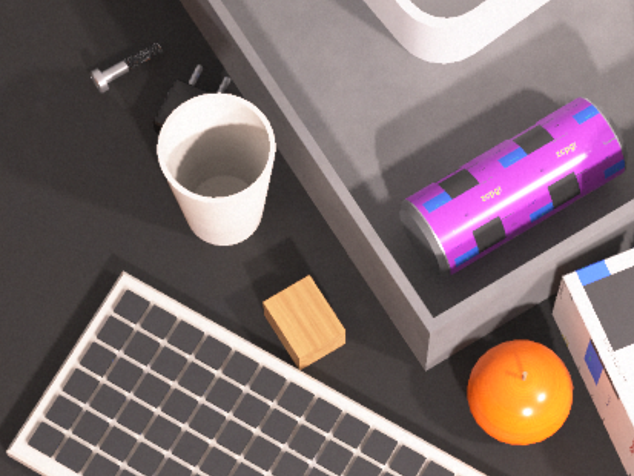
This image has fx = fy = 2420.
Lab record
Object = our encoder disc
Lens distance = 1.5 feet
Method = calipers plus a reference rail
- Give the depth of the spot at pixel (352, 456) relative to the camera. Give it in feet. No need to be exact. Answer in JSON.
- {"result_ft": 5}
